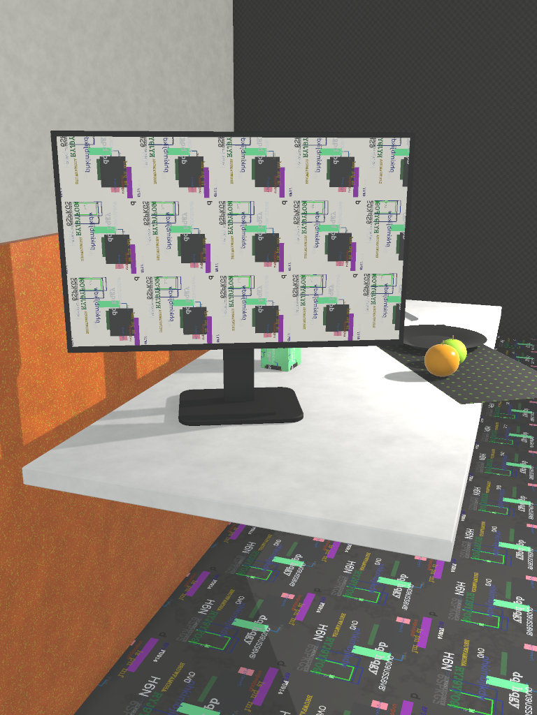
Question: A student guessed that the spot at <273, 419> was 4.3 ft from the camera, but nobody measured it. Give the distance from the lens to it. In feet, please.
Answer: 4.1 ft

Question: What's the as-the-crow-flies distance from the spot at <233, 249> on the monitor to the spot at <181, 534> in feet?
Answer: 3.3 ft

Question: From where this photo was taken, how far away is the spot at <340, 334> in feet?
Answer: 4.3 ft

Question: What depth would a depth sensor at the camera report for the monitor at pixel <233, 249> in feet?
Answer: 4.1 ft

